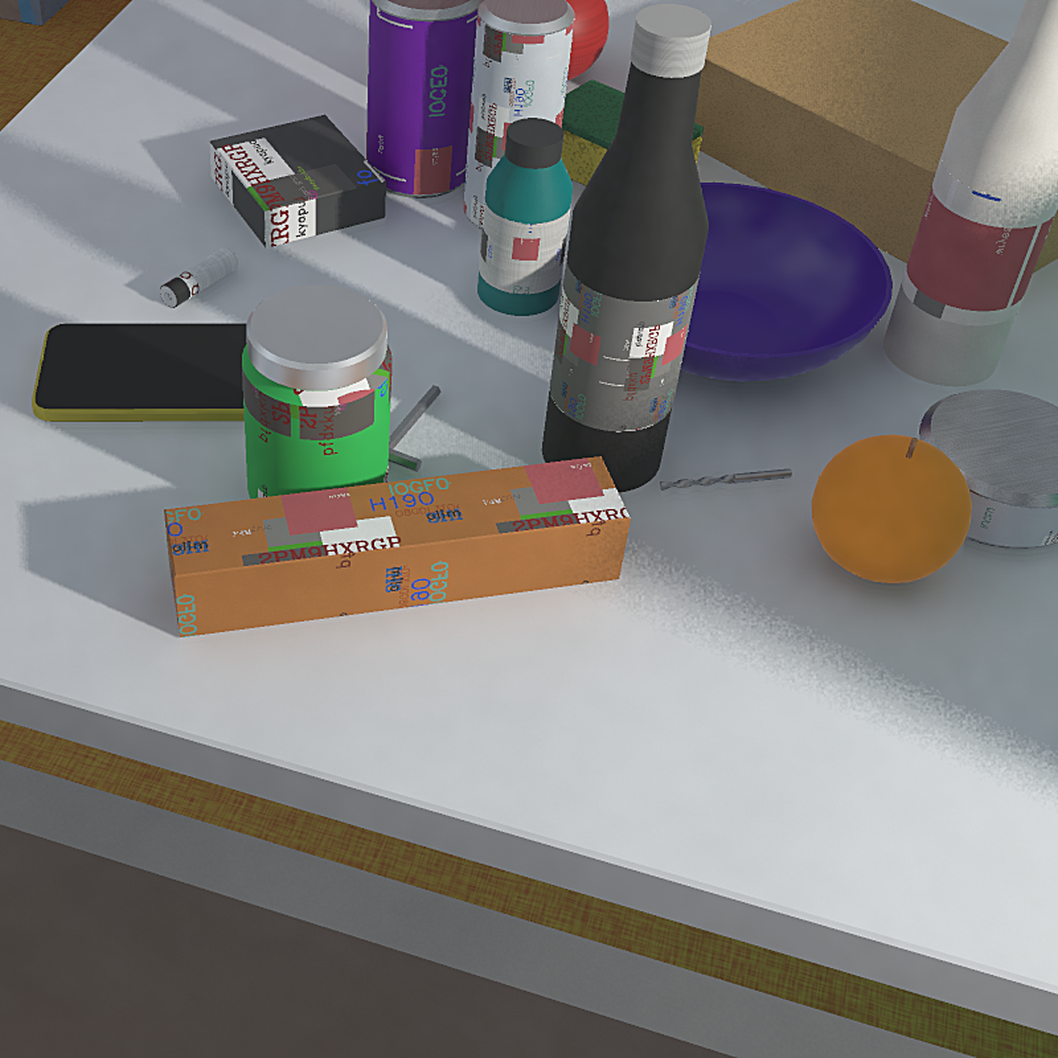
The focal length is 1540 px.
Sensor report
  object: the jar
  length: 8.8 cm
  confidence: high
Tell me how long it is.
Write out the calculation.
Physical span = 8.8 cm (your figure)
Answer: 8.8 cm
